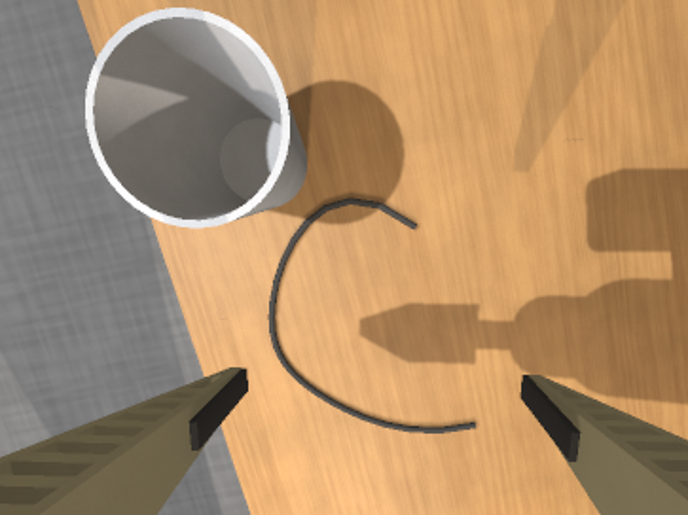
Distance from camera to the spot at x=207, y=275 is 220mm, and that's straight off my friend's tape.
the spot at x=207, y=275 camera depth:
220mm
